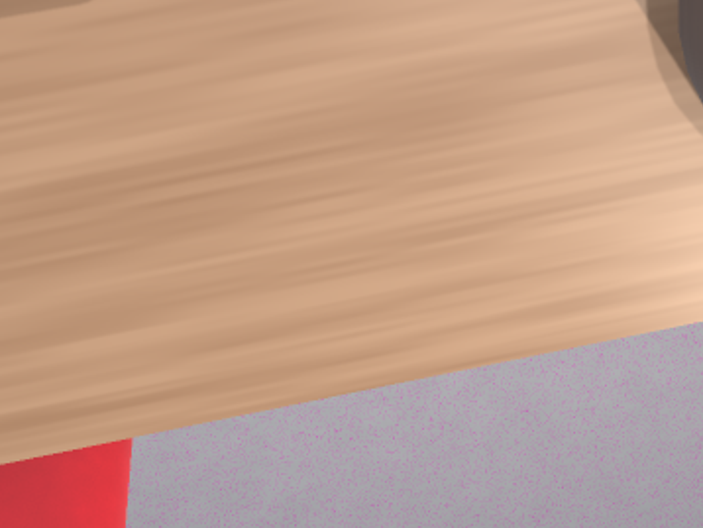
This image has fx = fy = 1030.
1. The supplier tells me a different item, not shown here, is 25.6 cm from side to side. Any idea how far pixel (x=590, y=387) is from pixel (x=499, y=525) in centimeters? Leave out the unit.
38.3
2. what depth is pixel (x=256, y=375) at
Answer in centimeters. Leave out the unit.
23.6
